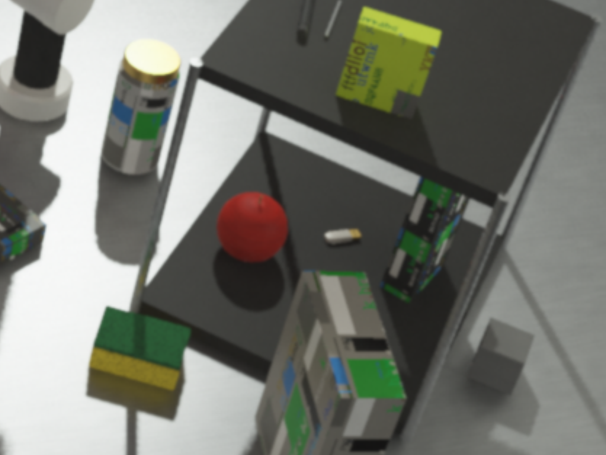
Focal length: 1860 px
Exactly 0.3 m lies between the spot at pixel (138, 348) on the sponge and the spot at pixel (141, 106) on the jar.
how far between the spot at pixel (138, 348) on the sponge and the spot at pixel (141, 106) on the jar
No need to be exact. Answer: 0.3 m
